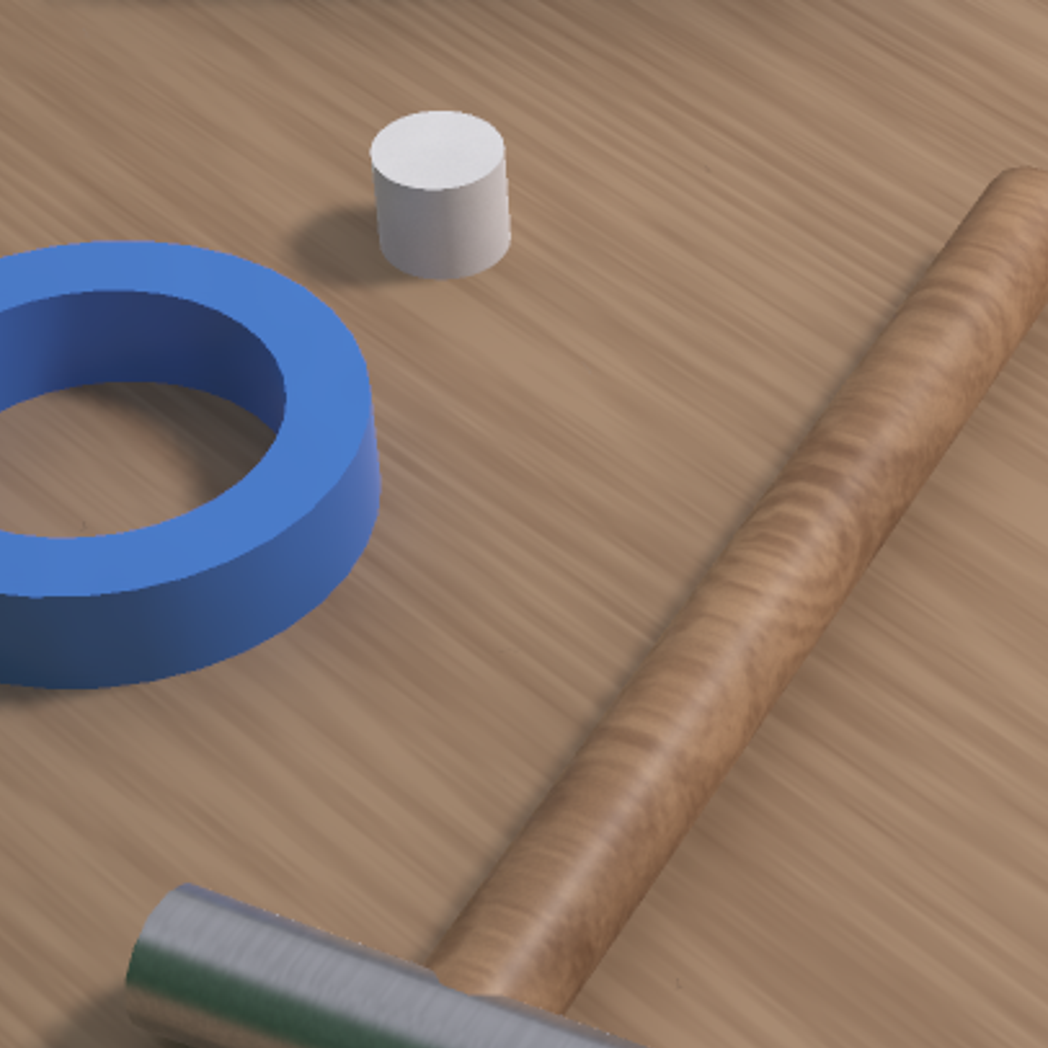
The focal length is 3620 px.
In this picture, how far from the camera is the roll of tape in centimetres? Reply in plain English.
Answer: Estimated at 68.6 centimetres.
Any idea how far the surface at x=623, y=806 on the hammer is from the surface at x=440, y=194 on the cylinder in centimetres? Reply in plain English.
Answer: Close to 18.8 centimetres.
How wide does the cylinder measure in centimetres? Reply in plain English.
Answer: Just about 2.8 centimetres.
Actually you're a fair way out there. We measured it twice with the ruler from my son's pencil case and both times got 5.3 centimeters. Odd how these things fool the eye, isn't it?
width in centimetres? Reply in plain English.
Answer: 5.3 centimetres
